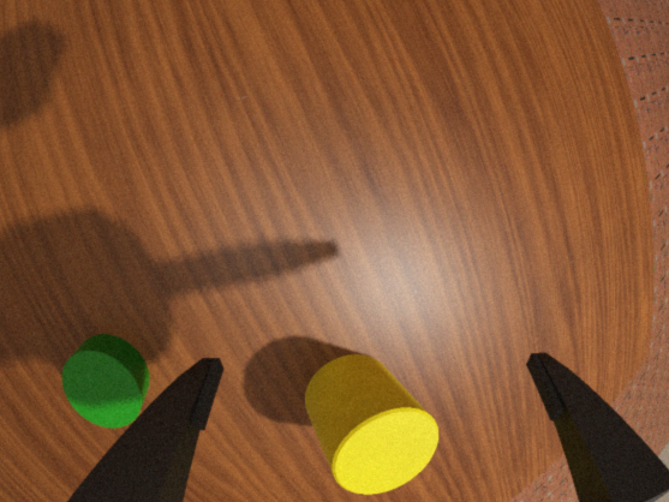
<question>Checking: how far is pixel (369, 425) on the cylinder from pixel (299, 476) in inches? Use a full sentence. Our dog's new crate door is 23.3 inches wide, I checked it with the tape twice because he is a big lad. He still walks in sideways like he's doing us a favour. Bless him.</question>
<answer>Measured point to point, pixel (369, 425) on the cylinder and pixel (299, 476) are 4 inches apart.</answer>
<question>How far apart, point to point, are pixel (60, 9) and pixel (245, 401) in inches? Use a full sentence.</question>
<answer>From pixel (60, 9) to pixel (245, 401) it is 9.3 inches.</answer>
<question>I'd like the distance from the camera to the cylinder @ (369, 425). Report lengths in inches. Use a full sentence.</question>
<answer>The scene depth at the cylinder @ (369, 425) is 4.9 inches.</answer>
